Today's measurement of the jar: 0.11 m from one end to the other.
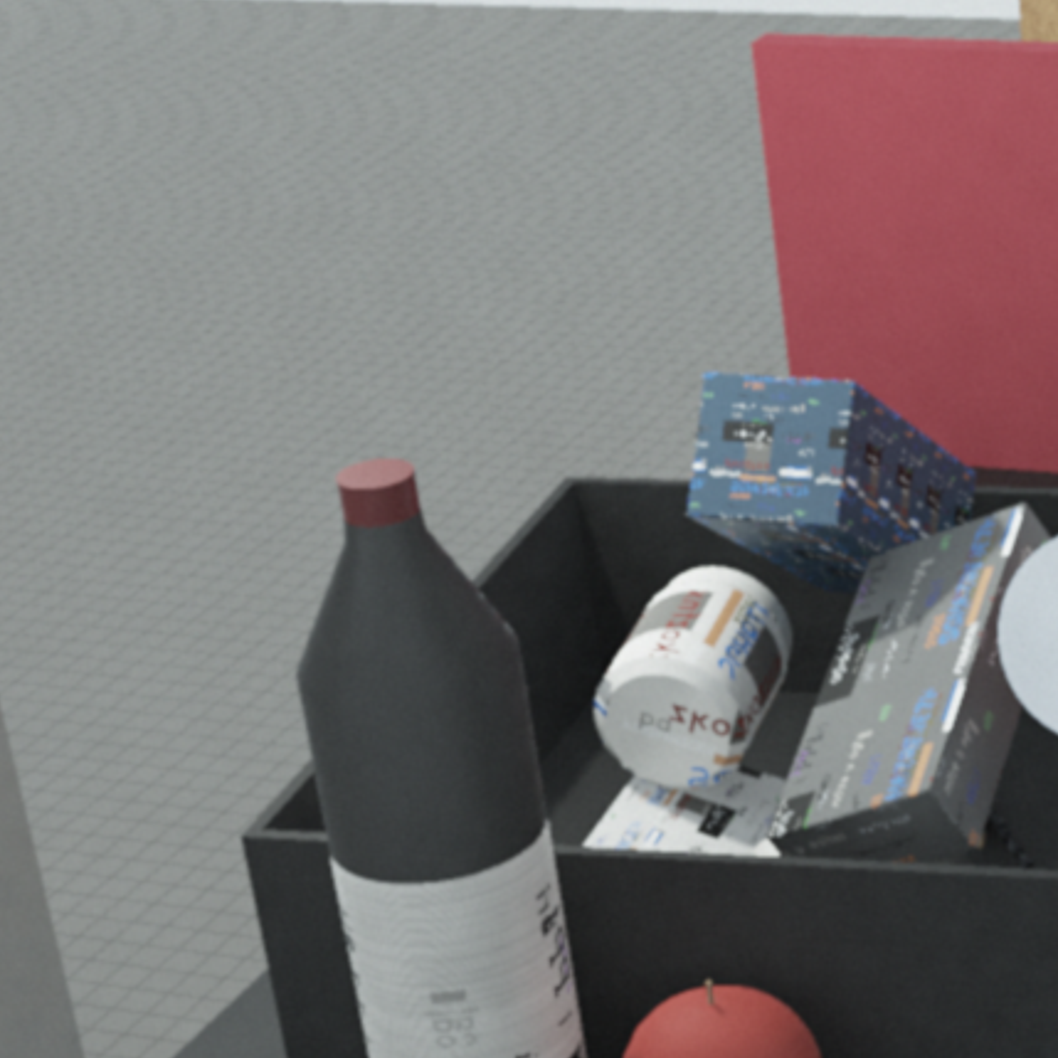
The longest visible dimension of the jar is 0.11 m.
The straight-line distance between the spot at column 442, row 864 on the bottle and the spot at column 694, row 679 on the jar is 0.26 m.
